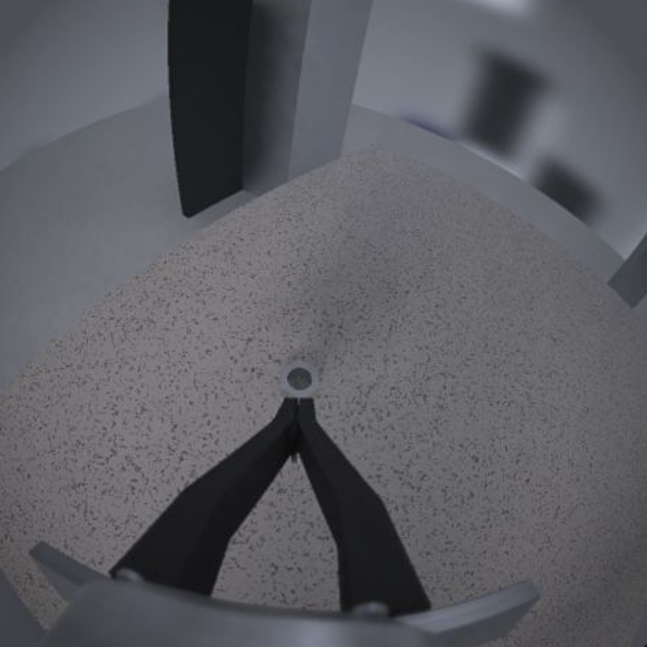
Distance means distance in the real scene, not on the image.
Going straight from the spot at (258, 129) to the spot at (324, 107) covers 37 cm.
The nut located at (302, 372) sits 20.8 cm from the camera.
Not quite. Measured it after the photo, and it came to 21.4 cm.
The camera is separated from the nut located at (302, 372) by 21.4 cm.
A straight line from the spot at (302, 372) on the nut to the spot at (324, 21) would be 152.7 cm long.
